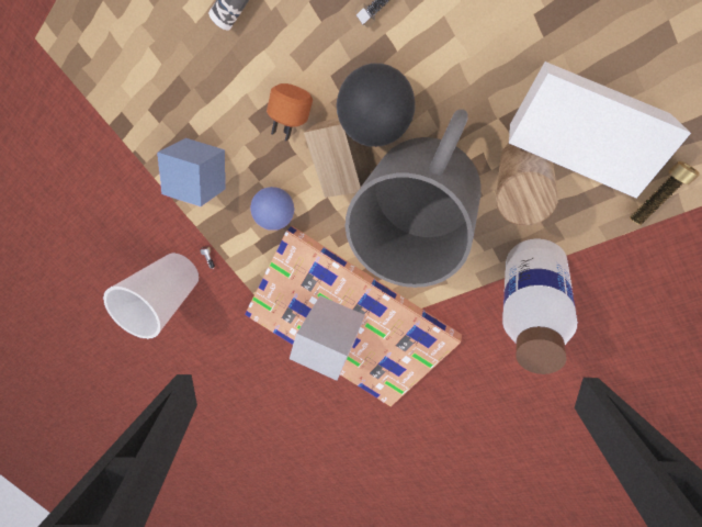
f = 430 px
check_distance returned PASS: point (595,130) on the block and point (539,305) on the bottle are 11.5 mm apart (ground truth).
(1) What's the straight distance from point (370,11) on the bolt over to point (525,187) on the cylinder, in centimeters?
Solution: 16.2 cm
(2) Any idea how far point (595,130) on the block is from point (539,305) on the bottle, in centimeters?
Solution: Roughly 11.5 cm. The 11.5 mm figure must have the wrong number or unit.
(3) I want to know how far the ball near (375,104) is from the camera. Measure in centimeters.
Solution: 28.7 cm
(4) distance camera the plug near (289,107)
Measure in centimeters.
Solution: 33 cm
